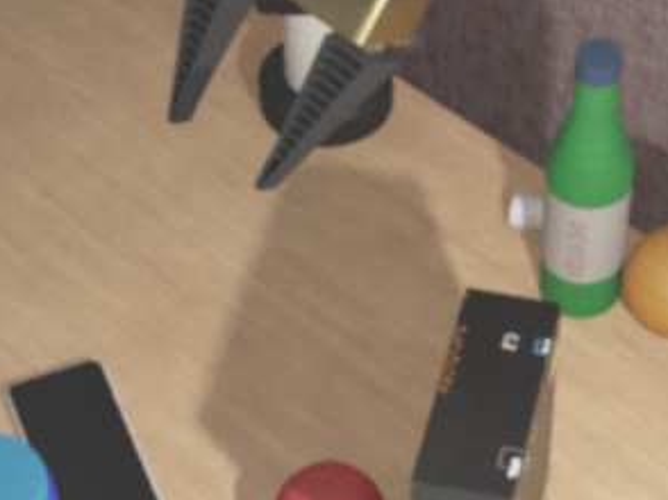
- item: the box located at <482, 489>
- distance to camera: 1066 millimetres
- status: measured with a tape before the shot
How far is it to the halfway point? 533 millimetres
